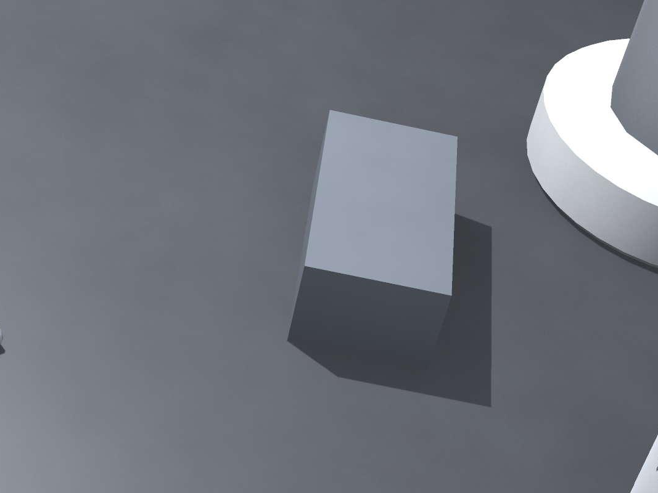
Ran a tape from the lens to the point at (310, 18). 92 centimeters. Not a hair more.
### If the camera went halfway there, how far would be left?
46 centimeters.

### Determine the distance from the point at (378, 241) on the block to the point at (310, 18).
27.7 centimeters.

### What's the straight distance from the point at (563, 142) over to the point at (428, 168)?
9.6 centimeters.

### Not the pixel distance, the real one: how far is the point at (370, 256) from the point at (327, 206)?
3.9 centimeters.

